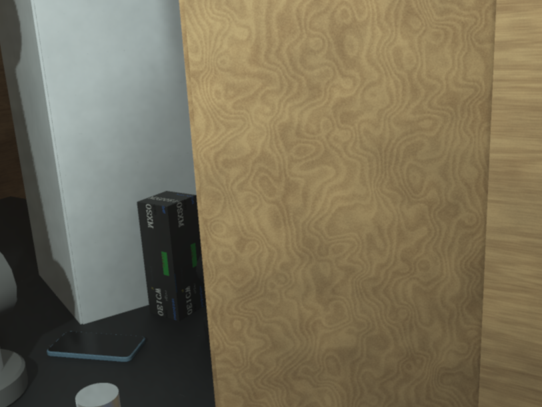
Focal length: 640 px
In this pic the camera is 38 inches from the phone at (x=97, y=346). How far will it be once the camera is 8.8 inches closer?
29.2 inches

